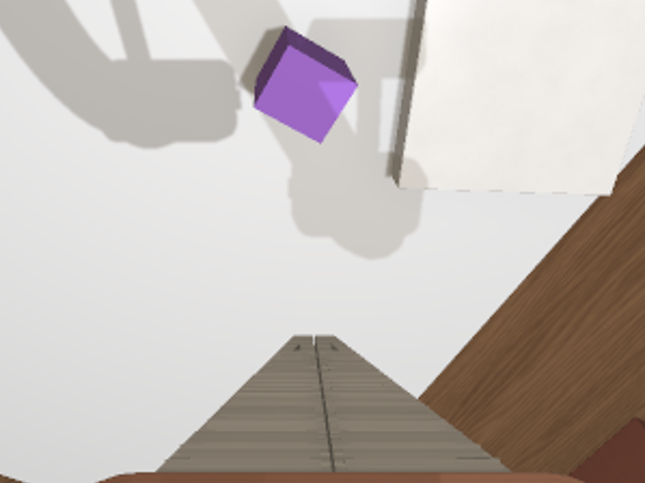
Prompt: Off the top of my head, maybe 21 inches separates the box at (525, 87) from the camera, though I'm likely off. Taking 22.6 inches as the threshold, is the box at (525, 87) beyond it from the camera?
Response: Nope

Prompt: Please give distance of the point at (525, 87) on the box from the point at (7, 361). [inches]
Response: 20.8 inches

